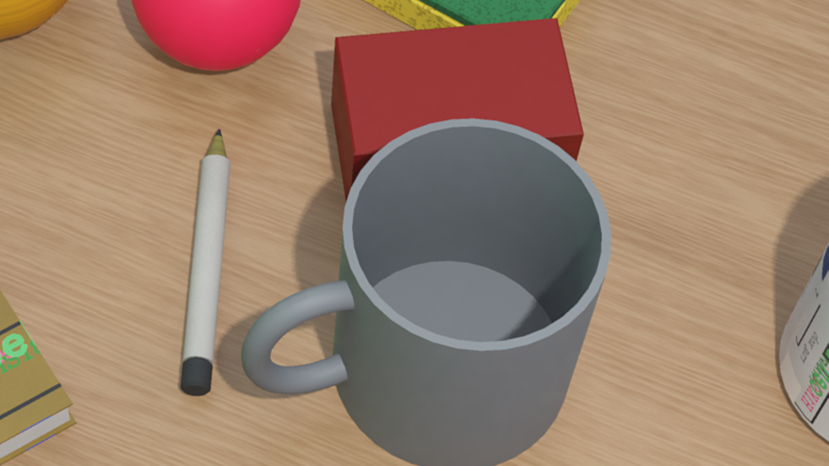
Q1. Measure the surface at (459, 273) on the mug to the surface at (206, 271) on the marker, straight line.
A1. 94 millimetres

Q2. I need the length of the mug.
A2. 125 millimetres

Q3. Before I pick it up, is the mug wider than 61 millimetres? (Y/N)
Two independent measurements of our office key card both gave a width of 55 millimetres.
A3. Y

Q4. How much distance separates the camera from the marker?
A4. 704 millimetres

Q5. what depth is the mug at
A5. 714 millimetres

